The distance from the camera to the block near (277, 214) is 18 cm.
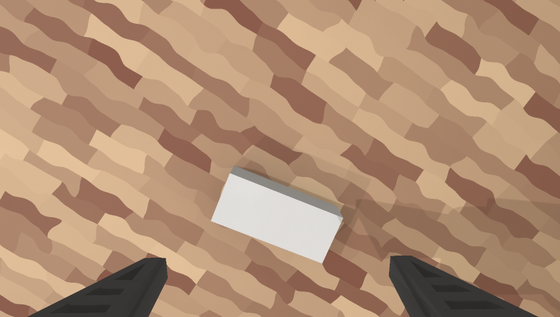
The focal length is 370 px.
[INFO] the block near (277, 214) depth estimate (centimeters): 18
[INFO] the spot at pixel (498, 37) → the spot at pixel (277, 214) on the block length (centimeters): 14.2
